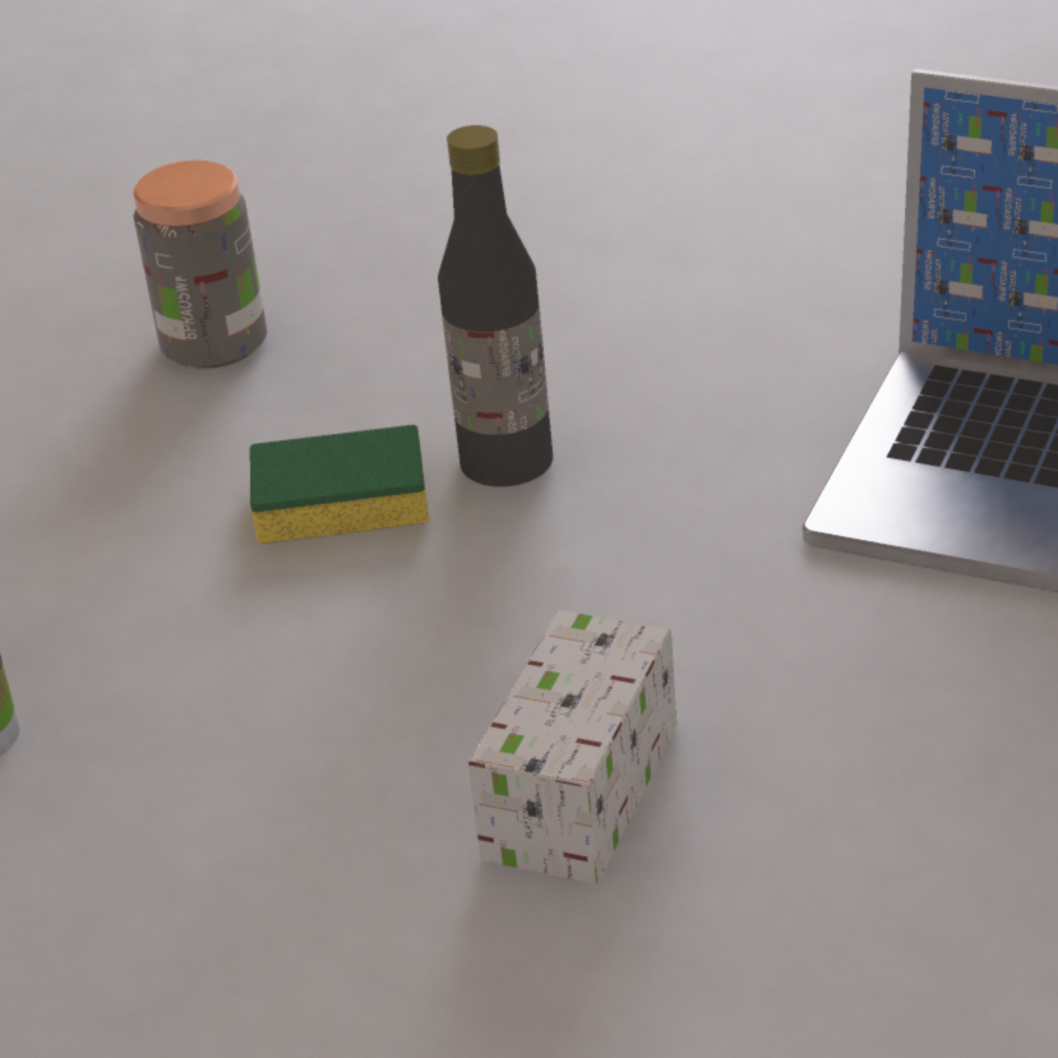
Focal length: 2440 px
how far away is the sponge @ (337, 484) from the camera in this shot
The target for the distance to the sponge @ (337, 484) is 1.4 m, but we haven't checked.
Approximately 1.5 m.
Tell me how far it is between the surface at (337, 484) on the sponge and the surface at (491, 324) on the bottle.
The distance is about 0.14 m.
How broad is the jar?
Just about 0.07 m.
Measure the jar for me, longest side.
That's around 0.14 m.
